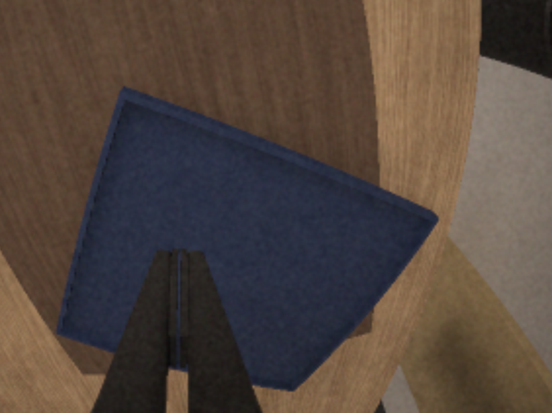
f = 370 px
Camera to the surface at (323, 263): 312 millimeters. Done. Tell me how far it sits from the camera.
312 millimeters
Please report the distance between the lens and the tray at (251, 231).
283 millimeters
